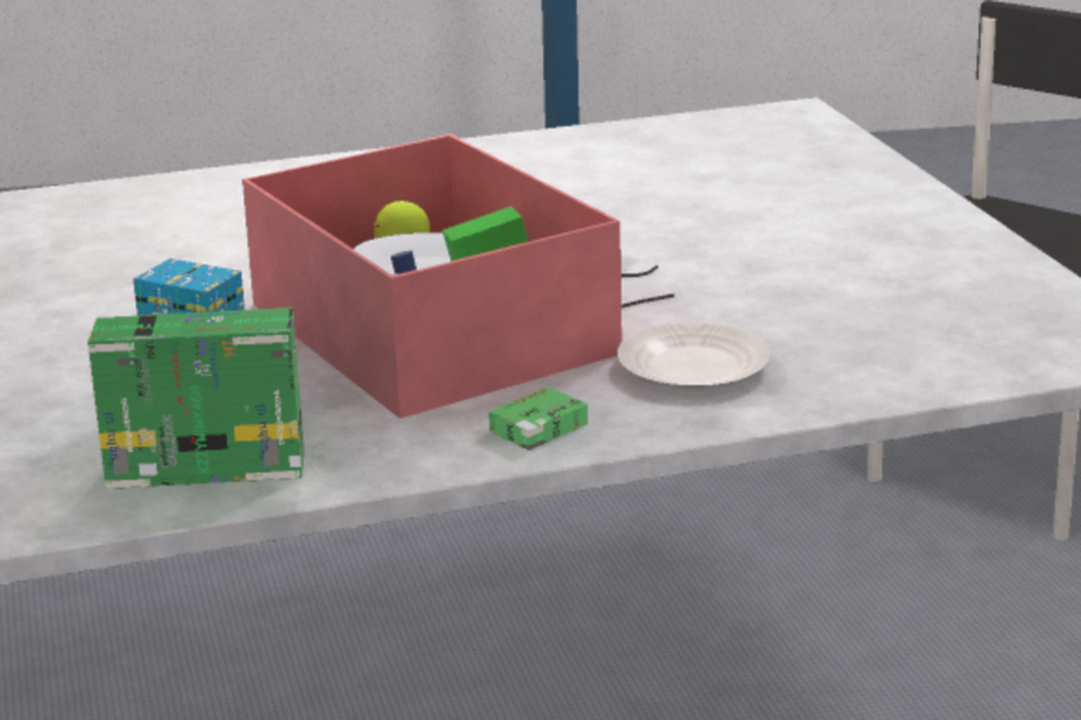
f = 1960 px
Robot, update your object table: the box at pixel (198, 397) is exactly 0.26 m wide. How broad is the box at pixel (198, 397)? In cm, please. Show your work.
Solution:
Real size ~ 26.0 cm (as stated)
There's nothing to calculate: the width is 26.0 cm.
